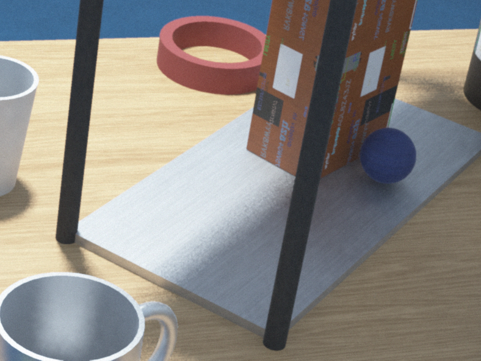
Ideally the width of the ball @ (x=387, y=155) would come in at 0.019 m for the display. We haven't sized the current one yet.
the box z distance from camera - 1.058 m
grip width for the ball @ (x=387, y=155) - 0.04 m
